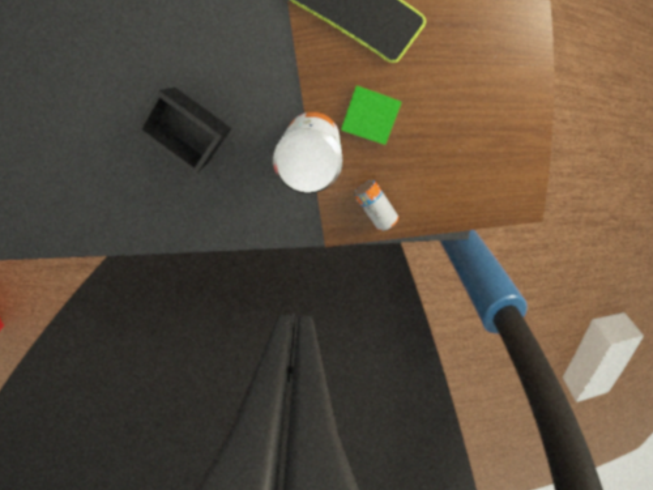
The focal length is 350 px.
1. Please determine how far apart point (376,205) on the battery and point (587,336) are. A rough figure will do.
208 cm
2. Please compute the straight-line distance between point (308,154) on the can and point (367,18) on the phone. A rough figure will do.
19 cm
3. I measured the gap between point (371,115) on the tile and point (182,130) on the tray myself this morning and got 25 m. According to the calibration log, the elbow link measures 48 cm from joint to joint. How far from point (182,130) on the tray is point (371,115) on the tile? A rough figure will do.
It looks closer to 25 cm, so I'd double-check that 25 m.
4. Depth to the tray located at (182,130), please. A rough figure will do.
42 cm
